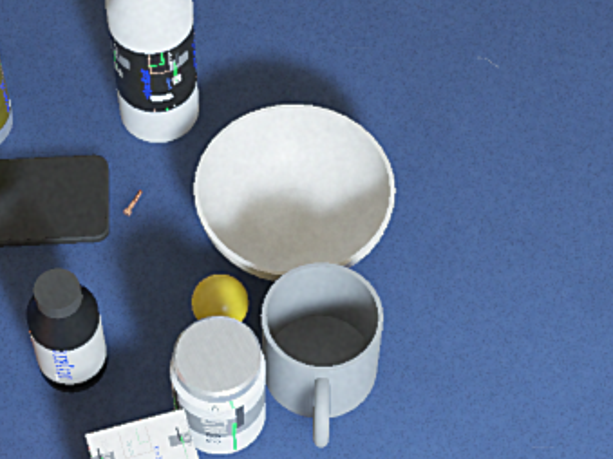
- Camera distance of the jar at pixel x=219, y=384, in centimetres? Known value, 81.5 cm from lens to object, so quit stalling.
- 81.5 cm
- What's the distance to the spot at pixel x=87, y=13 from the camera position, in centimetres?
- 101.1 cm
